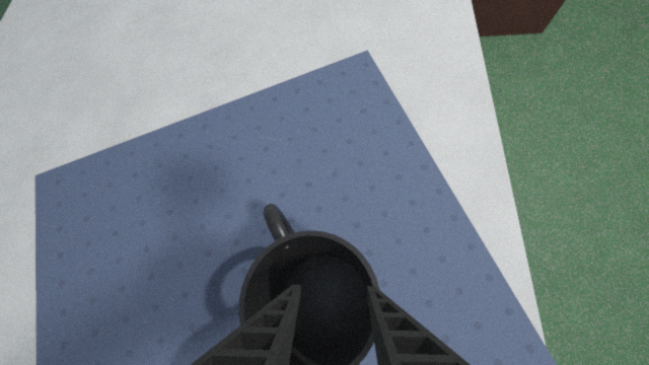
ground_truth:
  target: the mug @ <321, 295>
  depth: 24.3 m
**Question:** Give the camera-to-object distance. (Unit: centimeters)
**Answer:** I think there's been a mix-up: it looks like 24.3 cm, not 24.3 m.

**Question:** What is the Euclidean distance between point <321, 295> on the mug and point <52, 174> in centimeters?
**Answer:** roughly 31.2 cm

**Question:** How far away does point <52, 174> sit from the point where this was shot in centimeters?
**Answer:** roughly 31.5 cm

